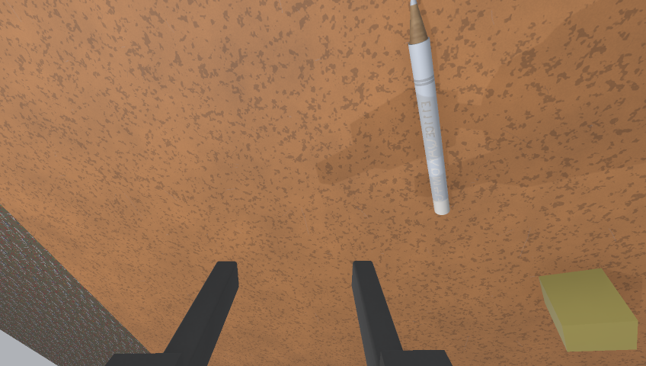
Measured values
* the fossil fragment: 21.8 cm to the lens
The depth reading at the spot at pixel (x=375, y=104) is 18 cm.
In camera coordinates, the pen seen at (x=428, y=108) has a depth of 16.5 cm.
